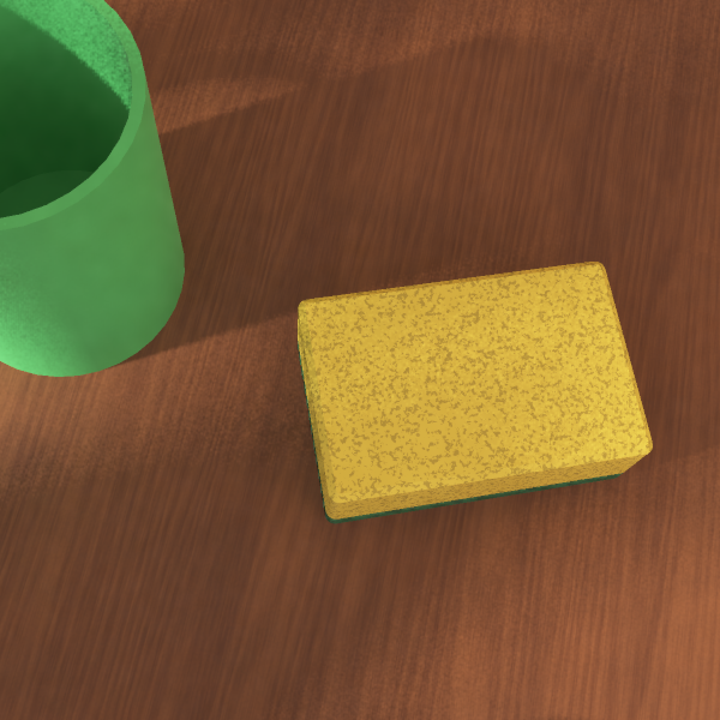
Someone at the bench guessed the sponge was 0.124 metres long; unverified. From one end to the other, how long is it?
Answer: About 0.092 metres
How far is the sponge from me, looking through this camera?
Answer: About 0.29 metres
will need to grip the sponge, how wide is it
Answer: About 0.063 metres
